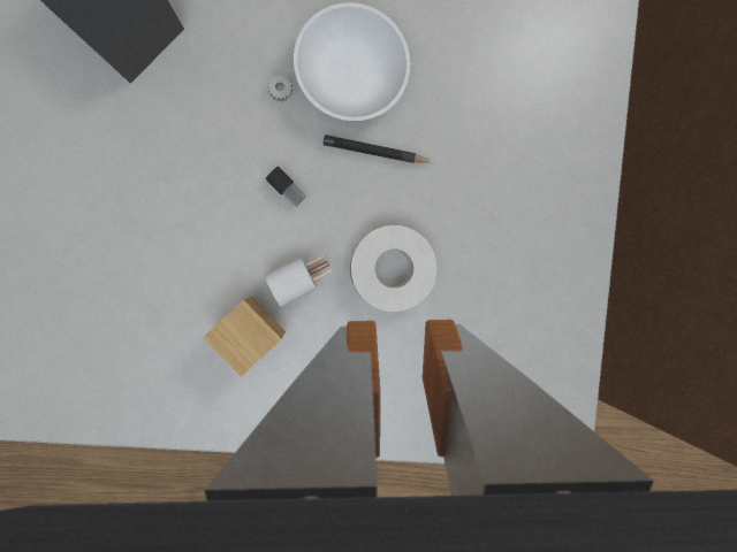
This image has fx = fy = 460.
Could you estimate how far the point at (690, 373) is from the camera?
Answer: Somewhere near 0.565 m.
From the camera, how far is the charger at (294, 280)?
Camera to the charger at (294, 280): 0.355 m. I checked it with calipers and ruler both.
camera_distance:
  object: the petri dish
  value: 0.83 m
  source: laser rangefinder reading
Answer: 0.355 m.
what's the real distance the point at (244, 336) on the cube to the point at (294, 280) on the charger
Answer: I get 0.056 m.
